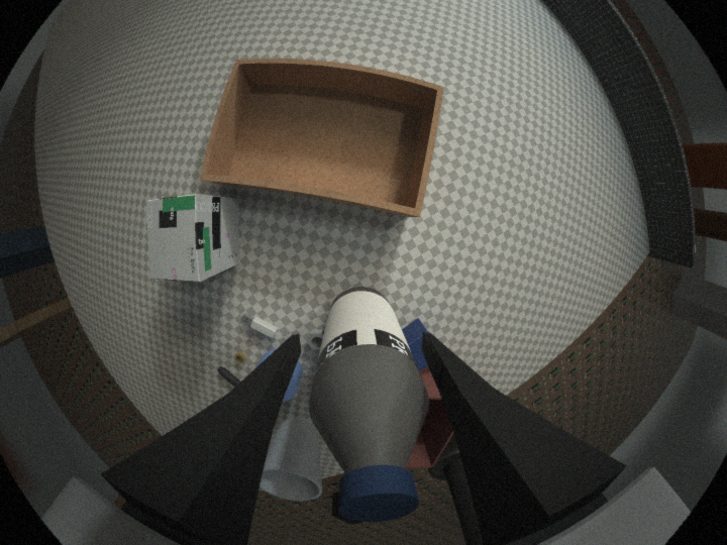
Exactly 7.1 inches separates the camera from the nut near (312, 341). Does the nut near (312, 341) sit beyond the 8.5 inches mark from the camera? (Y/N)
N

